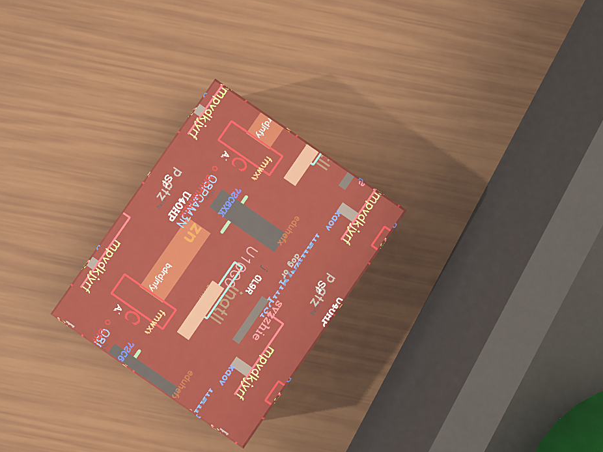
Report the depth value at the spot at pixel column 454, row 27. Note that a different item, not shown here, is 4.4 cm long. approx. 22 cm
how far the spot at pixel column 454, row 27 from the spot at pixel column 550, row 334 approx. 11.6 cm
